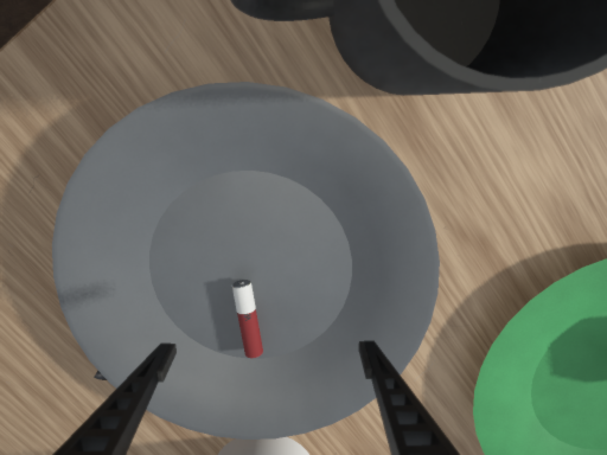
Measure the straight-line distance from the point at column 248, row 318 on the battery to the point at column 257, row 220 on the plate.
around 5.3 centimetres
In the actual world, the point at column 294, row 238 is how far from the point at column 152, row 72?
around 10.9 centimetres
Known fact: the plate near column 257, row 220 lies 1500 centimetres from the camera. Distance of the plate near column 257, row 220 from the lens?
Roughly 22.1 centimetres. The 1500 centimetres figure must have the wrong number or unit.
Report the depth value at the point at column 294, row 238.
around 22.4 centimetres
